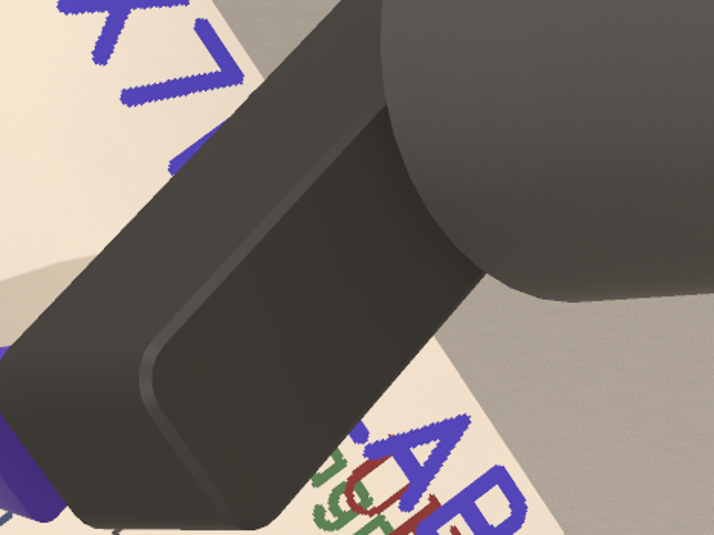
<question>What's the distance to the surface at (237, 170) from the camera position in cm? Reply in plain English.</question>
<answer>That's 40.6 cm.</answer>
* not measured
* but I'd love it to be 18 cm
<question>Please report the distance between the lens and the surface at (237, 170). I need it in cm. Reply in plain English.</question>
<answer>About 40.6 cm from the camera.</answer>
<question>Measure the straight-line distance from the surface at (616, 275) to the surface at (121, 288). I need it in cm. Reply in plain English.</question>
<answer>5.6 cm or so.</answer>
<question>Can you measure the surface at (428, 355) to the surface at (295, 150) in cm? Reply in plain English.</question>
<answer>It's about 9.1 cm.</answer>
